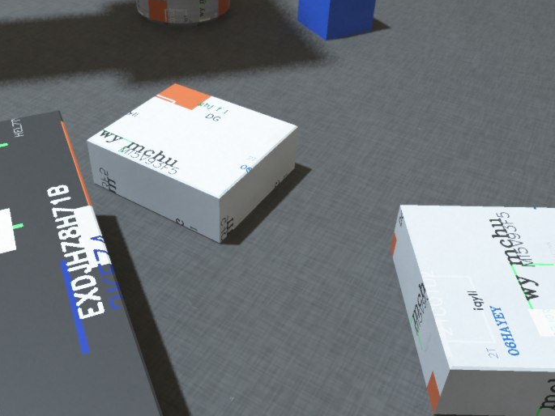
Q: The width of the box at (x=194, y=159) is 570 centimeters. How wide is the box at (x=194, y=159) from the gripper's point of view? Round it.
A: That 570 centimeters doesn't fit this picture. I'd estimate 9 centimeters.
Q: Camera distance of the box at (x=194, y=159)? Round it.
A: 30 centimeters.
